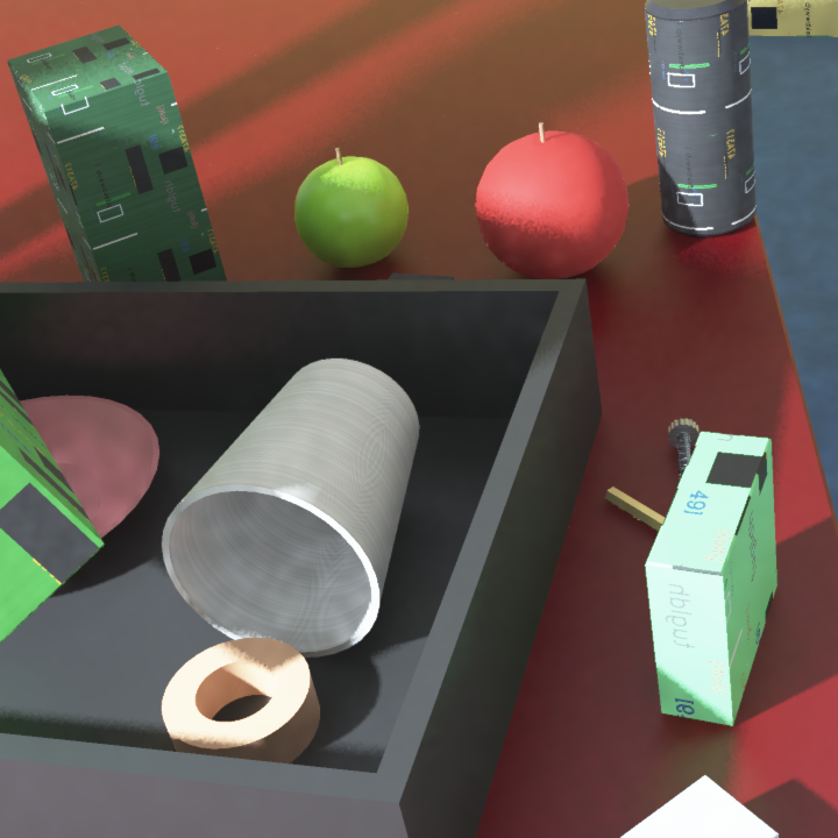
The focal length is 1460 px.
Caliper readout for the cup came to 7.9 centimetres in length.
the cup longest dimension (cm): 7.9
